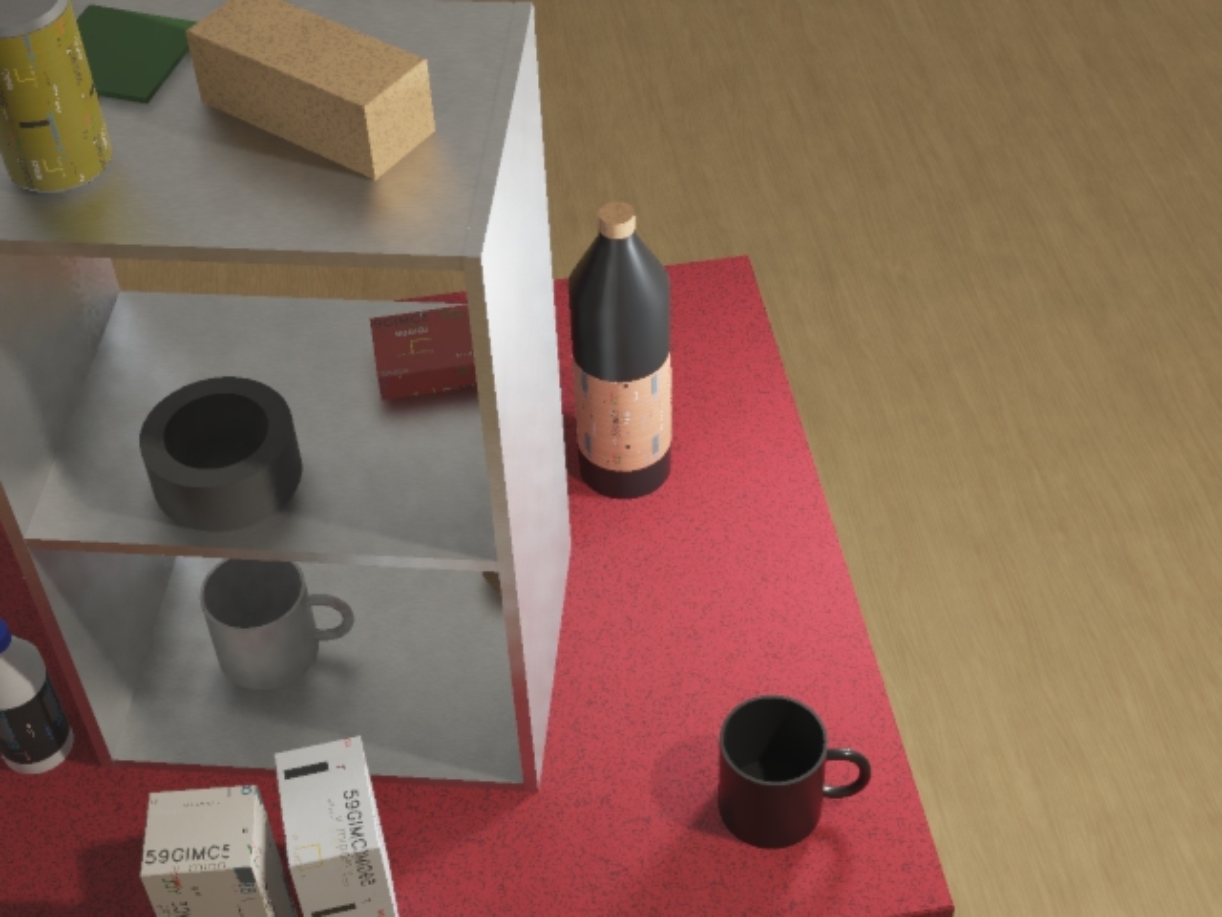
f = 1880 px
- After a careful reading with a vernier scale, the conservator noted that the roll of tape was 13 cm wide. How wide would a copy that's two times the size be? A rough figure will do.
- 26 cm
